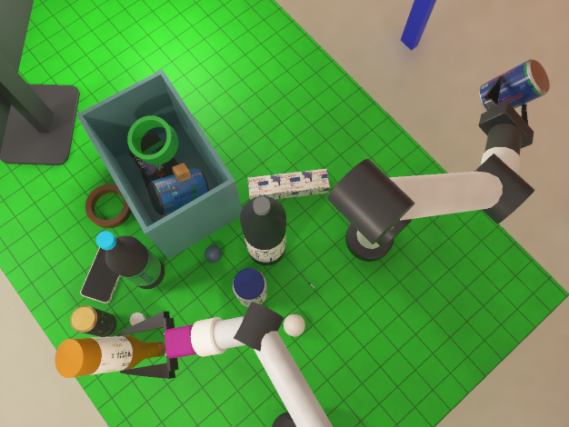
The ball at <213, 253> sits 114 centimeters from the camera.
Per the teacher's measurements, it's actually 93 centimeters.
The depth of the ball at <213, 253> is 93 centimeters.
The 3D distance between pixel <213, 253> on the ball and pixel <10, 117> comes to 51.7 centimeters.
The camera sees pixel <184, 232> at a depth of 88.1 centimeters.
